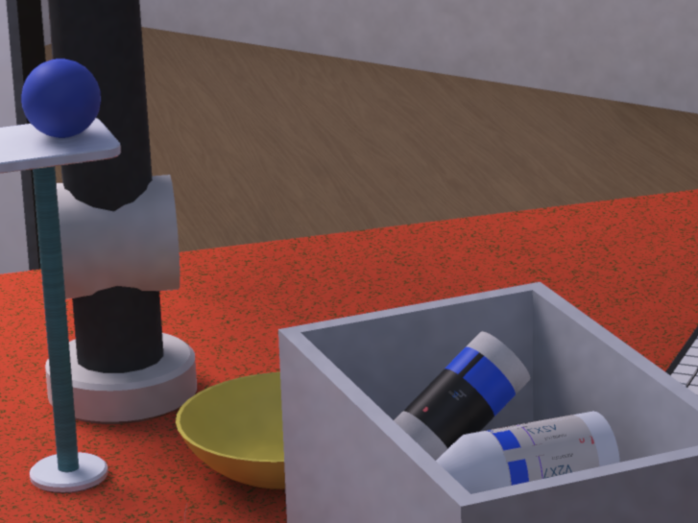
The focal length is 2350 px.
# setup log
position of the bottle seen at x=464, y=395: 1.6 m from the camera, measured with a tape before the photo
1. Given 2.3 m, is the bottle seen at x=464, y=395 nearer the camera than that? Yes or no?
yes
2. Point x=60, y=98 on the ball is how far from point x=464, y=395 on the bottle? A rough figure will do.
In the real scene, point x=464, y=395 on the bottle and point x=60, y=98 on the ball are separated by 0.4 m, point to point.
